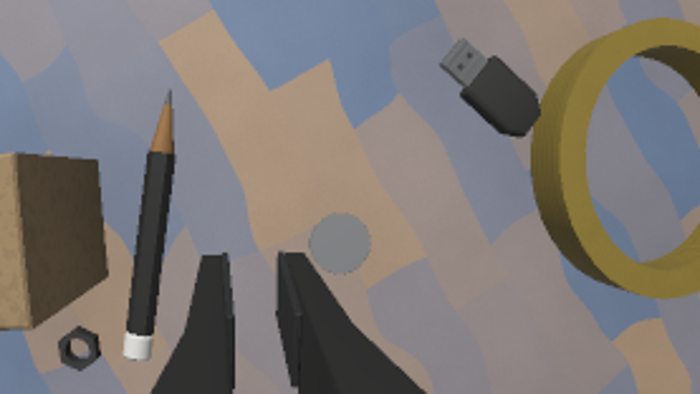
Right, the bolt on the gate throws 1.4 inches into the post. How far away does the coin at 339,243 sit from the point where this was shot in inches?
8.7 inches, roughly.

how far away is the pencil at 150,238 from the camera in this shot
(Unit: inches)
It's roughly 8.1 inches from the lens.

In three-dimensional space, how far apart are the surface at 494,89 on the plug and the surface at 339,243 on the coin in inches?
Just about 2.8 inches.

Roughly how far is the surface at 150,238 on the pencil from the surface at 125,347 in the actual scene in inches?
They're about 1.5 inches apart.

